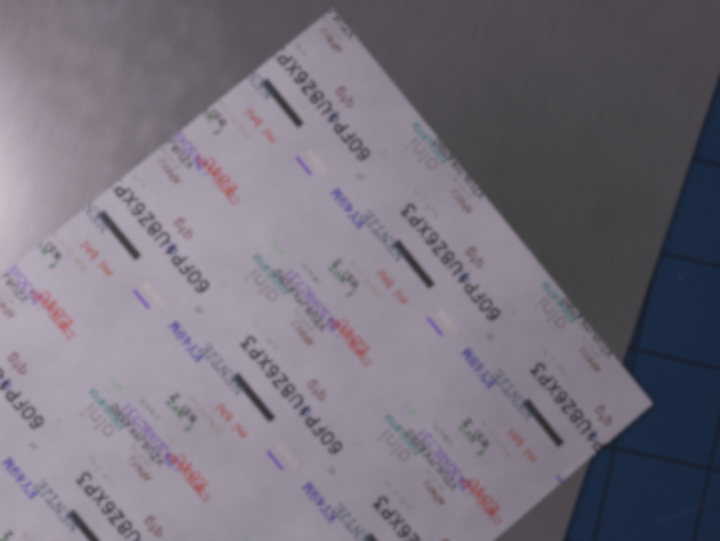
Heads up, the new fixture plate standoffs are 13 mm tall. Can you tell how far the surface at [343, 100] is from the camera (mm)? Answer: about 288 mm
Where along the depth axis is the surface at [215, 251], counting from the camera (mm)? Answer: about 281 mm
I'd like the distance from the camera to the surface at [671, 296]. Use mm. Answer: about 314 mm
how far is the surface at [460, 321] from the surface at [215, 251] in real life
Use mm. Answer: about 104 mm
